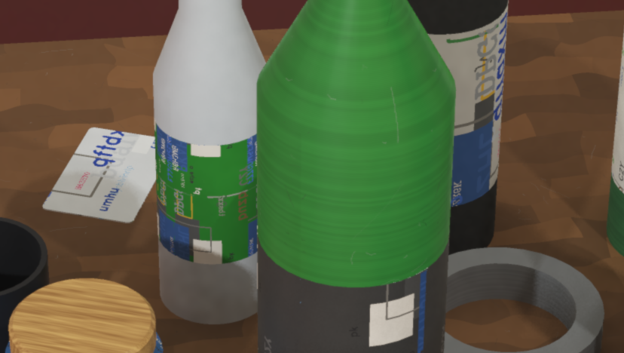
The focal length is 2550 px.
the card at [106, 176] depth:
147 centimetres.
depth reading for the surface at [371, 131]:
109 centimetres.
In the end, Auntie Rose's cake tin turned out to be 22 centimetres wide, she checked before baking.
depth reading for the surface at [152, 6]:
288 centimetres.
